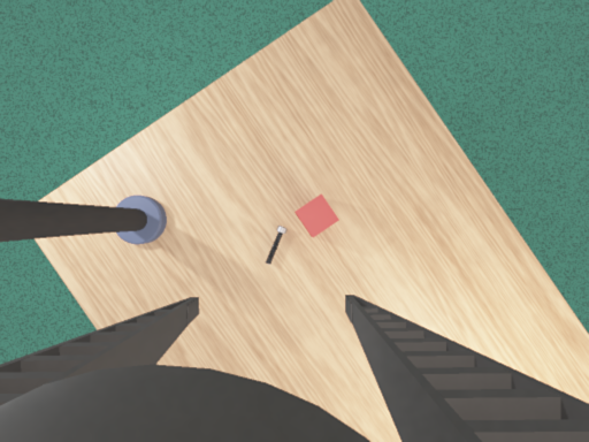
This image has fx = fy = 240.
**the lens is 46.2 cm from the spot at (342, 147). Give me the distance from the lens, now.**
46.2 cm

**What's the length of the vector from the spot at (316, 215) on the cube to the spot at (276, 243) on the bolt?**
9.4 cm

